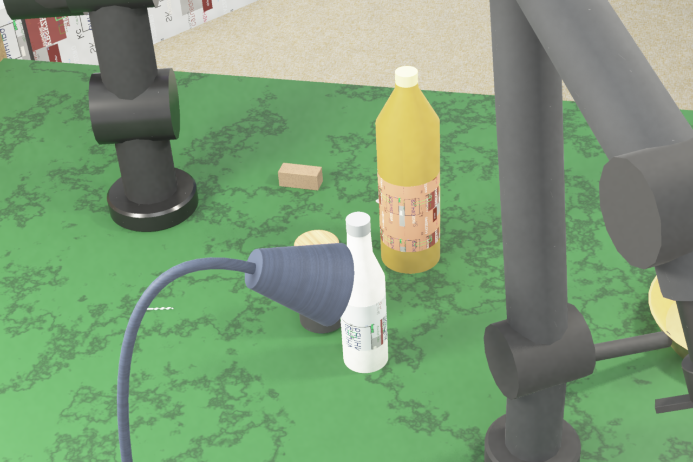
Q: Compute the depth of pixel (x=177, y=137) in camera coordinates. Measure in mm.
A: 1745 millimeters
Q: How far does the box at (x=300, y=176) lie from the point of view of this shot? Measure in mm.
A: 1850 millimeters
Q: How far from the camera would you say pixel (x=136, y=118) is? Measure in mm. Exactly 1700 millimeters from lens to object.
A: 1700 millimeters
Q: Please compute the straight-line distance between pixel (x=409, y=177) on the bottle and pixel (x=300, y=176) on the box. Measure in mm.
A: 323 millimeters
